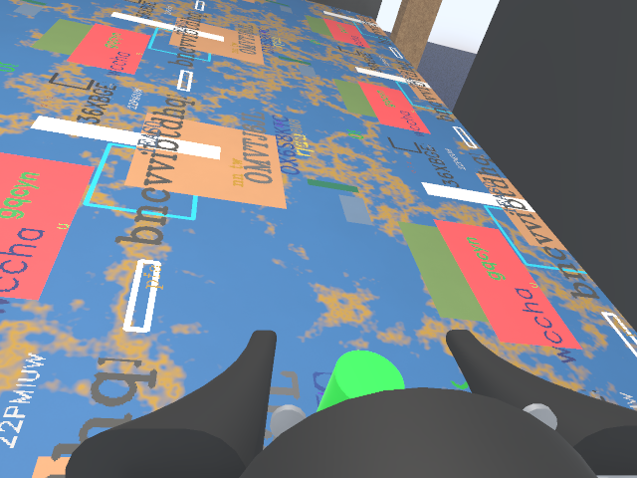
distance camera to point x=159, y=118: 44.7 centimetres
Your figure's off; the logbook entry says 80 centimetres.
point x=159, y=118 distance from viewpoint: 80 centimetres
